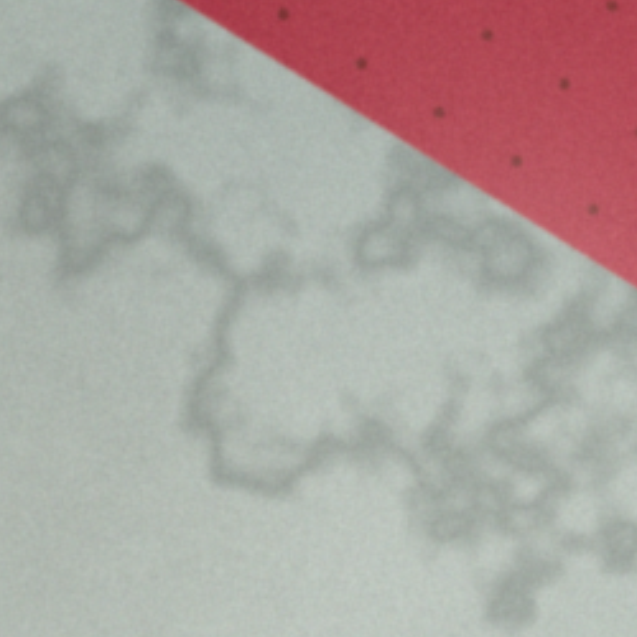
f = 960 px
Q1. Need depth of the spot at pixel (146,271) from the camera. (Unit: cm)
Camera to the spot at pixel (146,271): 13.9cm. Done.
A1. 13.9cm

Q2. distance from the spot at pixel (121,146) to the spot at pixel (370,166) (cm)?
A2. 3.7cm

